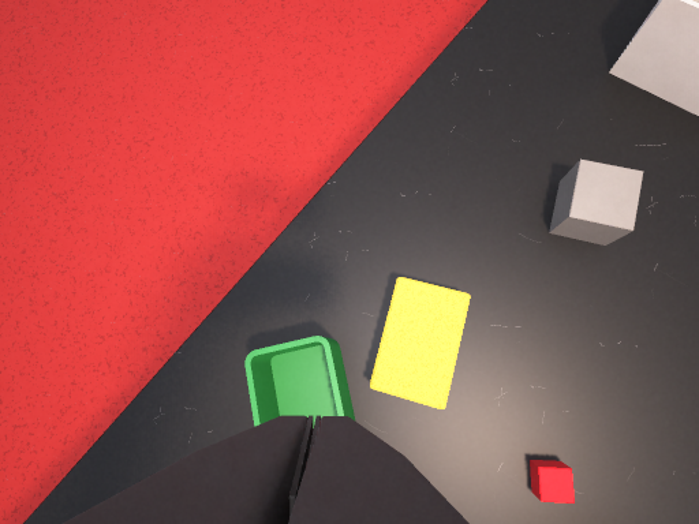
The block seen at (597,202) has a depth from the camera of 13 in.
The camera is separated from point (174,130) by 48.2 in.
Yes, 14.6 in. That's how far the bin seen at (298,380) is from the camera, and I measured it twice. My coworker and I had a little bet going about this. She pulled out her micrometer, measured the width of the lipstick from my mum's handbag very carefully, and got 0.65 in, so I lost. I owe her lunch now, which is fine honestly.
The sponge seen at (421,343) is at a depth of 13.3 in.
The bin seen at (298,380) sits 14.6 in from the camera.
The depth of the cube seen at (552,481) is 12.3 in.
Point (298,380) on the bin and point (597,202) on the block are 11.3 in apart.
